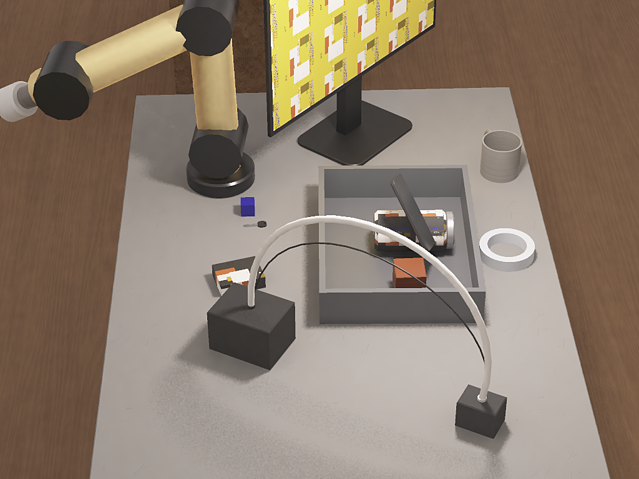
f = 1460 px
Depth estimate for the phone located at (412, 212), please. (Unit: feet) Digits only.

9

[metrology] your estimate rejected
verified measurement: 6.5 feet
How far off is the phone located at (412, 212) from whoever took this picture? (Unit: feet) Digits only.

6.5

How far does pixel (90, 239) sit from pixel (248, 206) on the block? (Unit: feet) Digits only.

2.7

